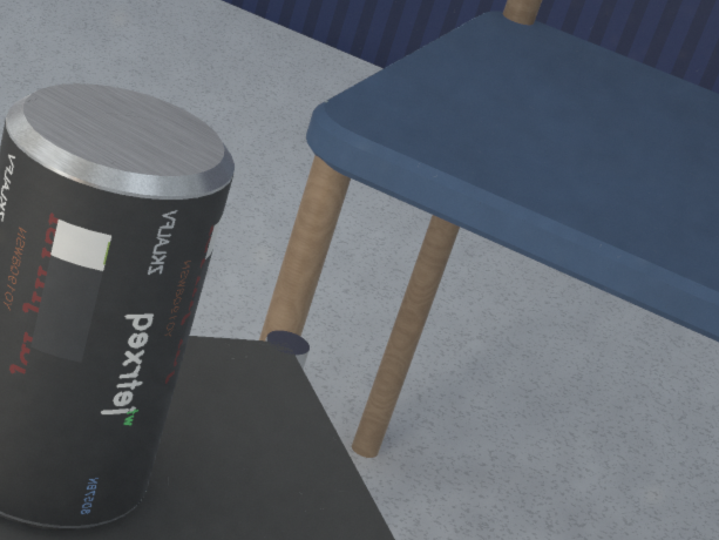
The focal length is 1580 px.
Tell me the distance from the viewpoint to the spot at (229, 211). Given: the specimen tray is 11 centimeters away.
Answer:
197.6 centimeters, roughly.
